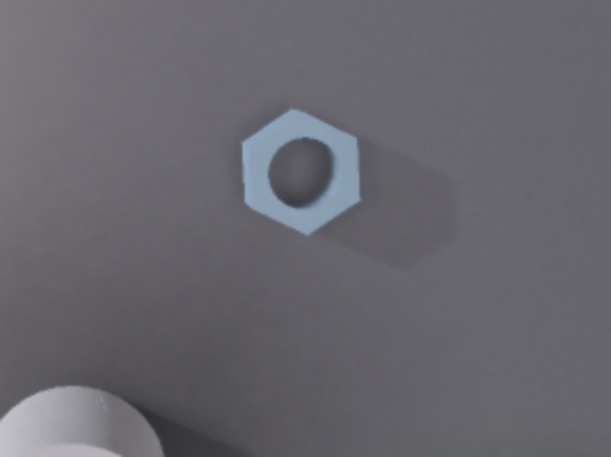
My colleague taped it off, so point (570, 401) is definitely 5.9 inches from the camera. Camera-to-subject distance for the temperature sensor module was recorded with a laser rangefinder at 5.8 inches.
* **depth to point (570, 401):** 5.9 inches.
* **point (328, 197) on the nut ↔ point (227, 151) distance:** 0.5 inches.
